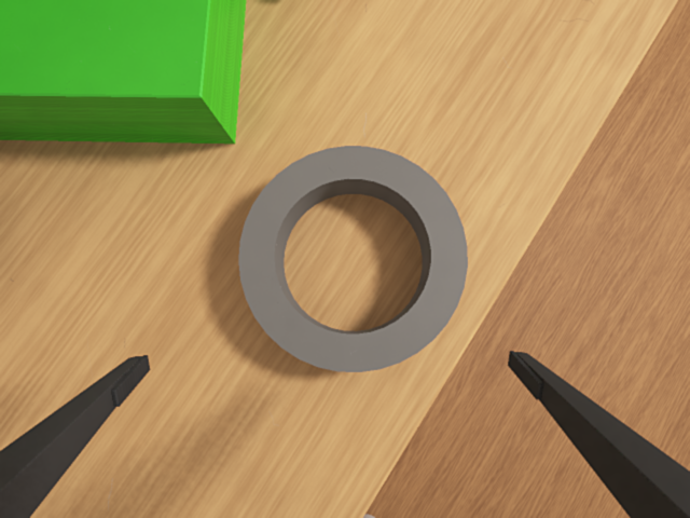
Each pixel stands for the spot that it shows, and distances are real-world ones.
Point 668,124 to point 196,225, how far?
Around 1.209m
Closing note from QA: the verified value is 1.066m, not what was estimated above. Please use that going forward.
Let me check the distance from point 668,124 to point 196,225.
1.066m
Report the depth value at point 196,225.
Around 0.181m
